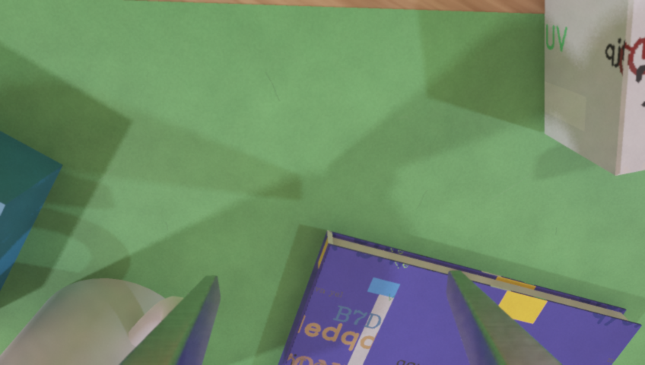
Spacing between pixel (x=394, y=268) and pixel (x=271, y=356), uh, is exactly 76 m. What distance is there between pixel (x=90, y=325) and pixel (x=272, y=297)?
69 mm
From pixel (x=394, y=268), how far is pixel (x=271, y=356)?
Roughly 76 mm. The 76 m figure must have the wrong number or unit.
